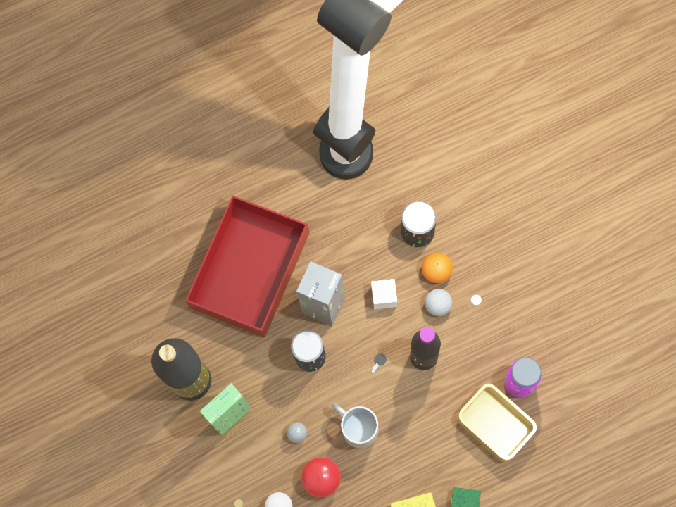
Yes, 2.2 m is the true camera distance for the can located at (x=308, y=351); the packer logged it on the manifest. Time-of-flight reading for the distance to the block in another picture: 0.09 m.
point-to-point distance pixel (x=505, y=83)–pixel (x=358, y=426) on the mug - 0.72 m.
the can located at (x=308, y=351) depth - 2.2 m.
